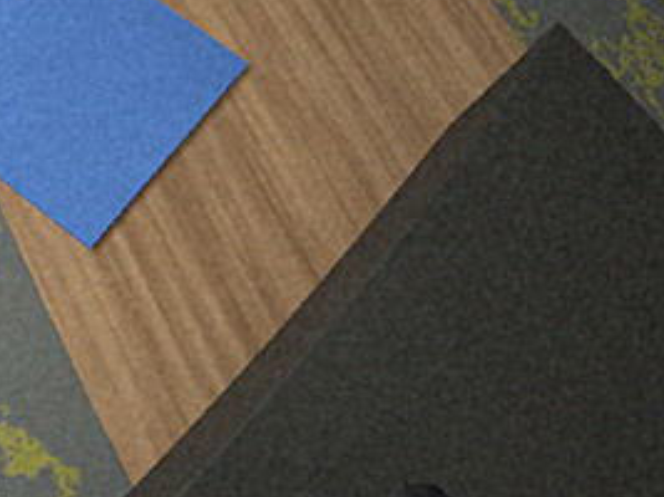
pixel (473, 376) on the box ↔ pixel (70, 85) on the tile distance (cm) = 15
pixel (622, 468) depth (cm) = 16
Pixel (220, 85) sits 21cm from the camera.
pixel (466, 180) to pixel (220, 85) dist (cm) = 9.2
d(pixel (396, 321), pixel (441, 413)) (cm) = 2
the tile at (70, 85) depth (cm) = 19.3
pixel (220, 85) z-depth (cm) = 21
